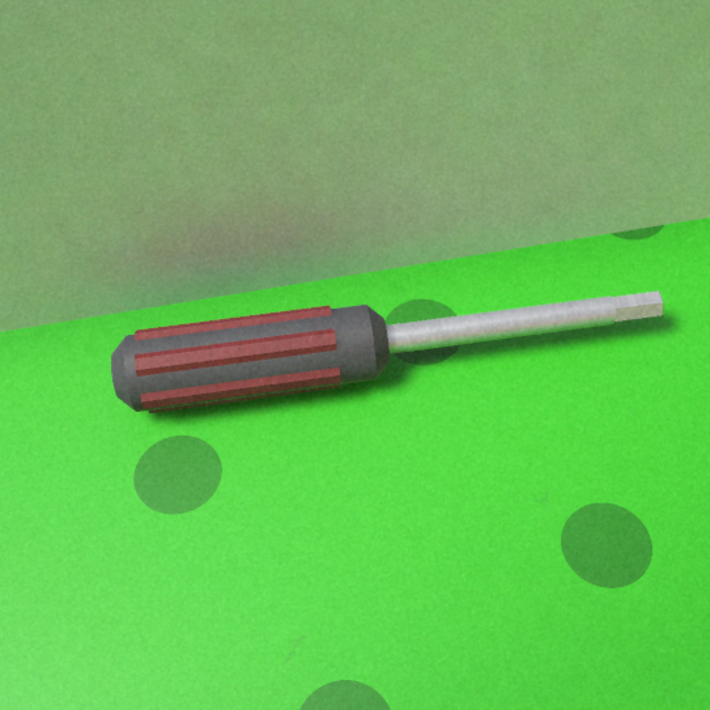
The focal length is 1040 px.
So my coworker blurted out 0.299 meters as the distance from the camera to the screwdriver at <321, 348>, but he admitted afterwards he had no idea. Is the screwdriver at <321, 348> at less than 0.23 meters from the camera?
yes
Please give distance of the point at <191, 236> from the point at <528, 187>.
0.067 meters
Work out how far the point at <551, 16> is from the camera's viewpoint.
0.172 meters
